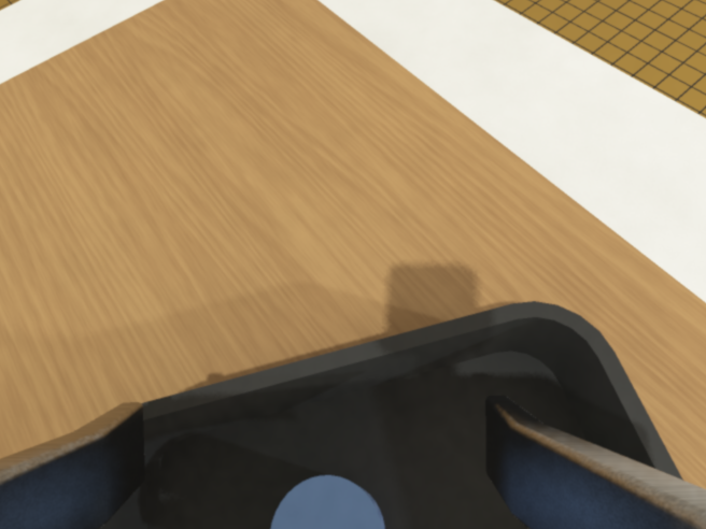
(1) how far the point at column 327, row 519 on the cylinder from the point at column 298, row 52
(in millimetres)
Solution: about 233 millimeters
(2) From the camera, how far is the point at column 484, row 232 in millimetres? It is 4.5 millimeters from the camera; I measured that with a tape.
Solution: About 202 millimeters, going by the photo. Is 4.5 millimeters a typo?
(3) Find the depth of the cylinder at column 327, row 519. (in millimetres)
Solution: about 129 millimeters
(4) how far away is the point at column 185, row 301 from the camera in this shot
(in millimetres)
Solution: about 199 millimeters
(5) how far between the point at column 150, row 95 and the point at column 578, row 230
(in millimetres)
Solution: about 228 millimeters
